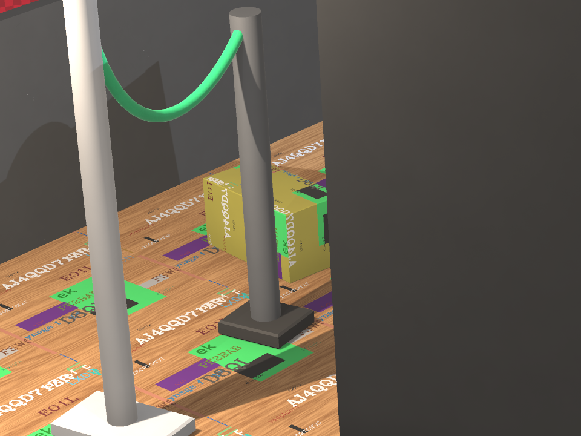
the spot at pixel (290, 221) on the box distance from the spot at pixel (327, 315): 10 cm.
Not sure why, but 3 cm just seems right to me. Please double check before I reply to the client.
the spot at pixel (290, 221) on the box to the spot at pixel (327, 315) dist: 10 cm.
